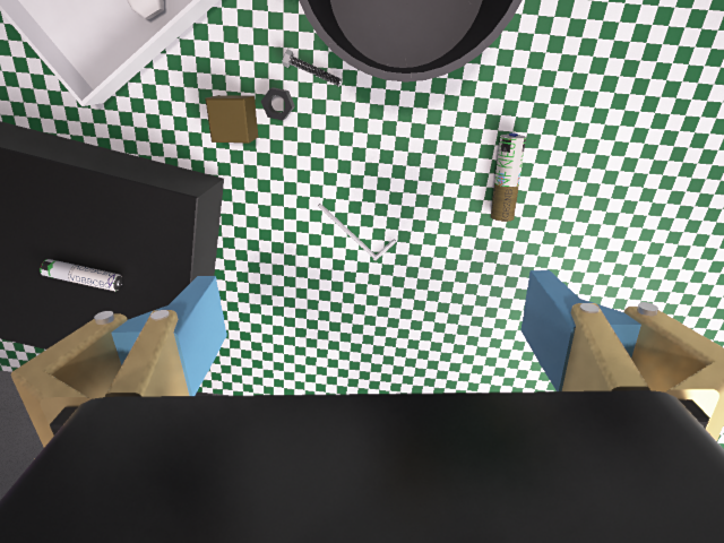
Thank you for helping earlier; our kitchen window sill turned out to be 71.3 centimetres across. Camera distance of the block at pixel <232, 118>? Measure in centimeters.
24.9 centimetres.
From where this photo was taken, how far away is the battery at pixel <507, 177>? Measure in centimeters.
26 centimetres.
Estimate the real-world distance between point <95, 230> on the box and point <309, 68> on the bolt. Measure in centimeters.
15.6 centimetres.
